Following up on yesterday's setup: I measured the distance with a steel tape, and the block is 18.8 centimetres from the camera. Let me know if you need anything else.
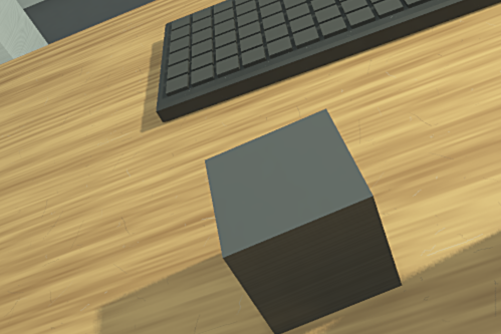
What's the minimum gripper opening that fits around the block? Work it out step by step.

Distance = 18.8 cm (as stated)
Endpoints: (221, 256), (372, 193)
Apparent size = √((372 − 221)² + (256 − 193)²) = 164 px
Focal length ≈ 530 px
Real size = distance × apparent size ÷ focal length = 18.8 × 164 ÷ 530 = 5.8 cm
